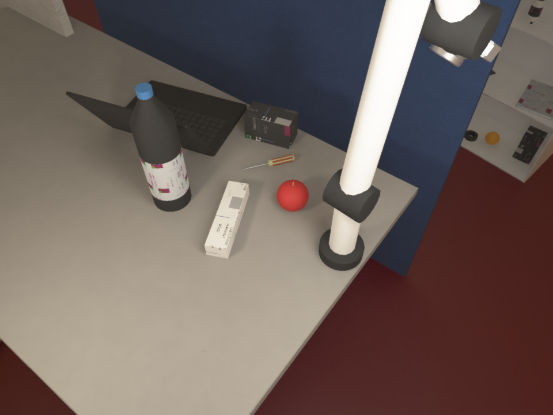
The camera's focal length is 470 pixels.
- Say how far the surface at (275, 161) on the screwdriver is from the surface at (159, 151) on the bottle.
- Around 0.321 m.
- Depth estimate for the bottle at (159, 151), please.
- The depth is 0.926 m.
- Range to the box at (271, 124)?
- Maybe 1.159 m.
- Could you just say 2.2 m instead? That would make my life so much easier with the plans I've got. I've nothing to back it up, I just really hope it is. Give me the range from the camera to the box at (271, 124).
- Estimated at 1.159 m.
